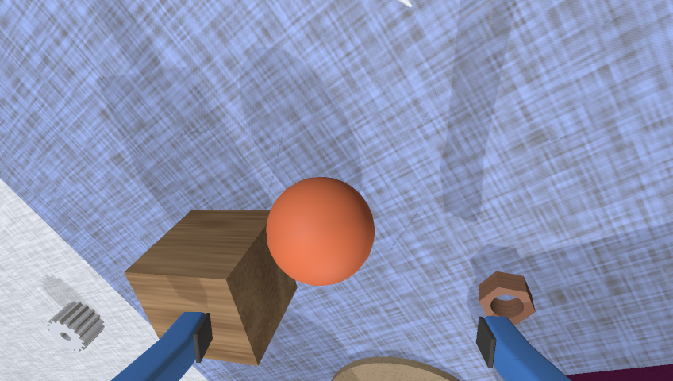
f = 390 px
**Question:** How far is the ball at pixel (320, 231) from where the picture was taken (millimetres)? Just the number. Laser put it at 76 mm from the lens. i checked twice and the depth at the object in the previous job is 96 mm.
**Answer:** 76

